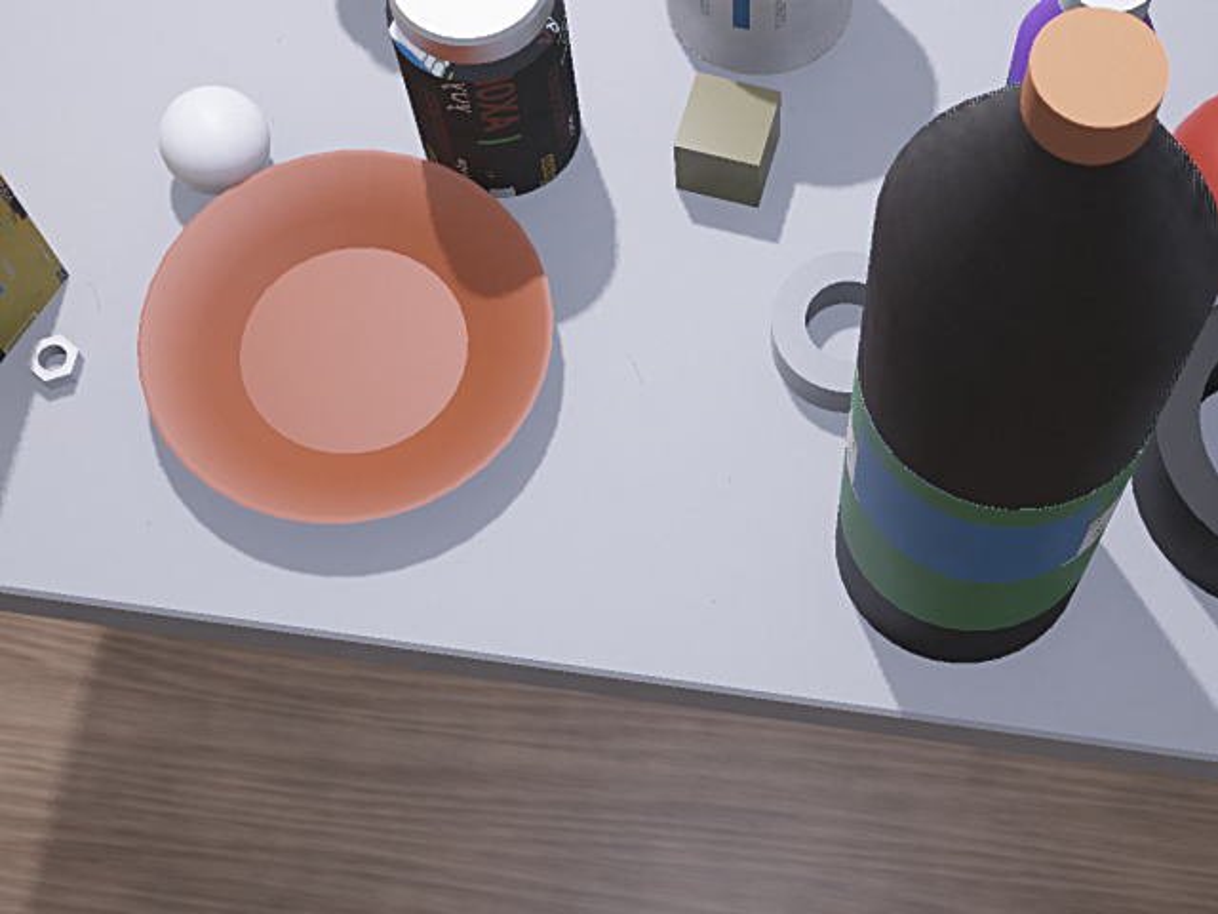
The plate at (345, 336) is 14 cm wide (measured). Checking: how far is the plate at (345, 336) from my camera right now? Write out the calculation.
Actual size: about 14.0 cm (as stated)
Opposite edges: (139, 337), (550, 337)
Size in pixels = 550 - 139 = 411 px
Focal length: about 2050 px
Depth = focal length * actual size / size in pixels = 2050 * 14.0 / 411 = 69.8 cm
